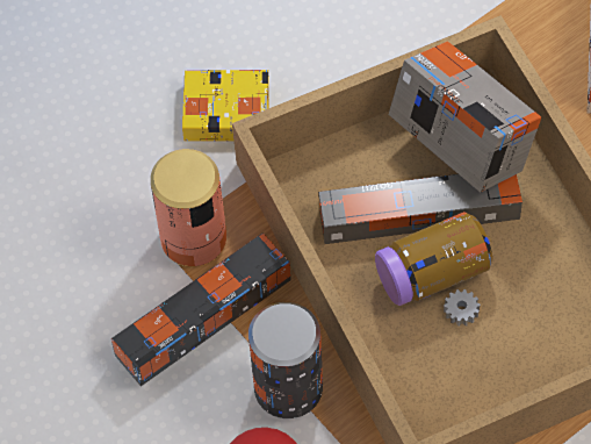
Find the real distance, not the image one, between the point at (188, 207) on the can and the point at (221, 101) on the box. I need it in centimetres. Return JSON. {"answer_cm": 20}
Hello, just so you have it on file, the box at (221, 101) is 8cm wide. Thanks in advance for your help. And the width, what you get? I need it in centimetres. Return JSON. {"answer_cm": 8}
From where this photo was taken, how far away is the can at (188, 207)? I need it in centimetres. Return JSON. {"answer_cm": 181}
